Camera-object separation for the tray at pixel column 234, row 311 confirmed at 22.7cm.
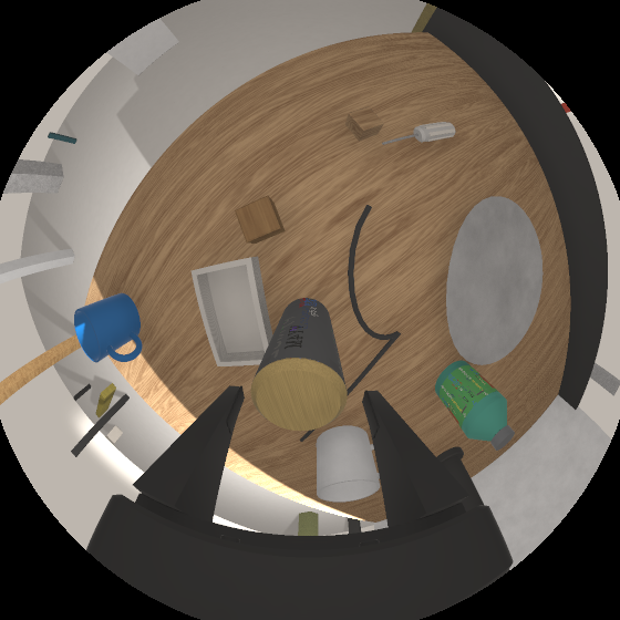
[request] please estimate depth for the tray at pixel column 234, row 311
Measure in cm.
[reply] According to the information above, 22.7cm.
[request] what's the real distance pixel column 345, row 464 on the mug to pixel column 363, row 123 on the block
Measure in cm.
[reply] 39.9cm
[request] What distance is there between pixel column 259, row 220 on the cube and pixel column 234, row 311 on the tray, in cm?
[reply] 11cm
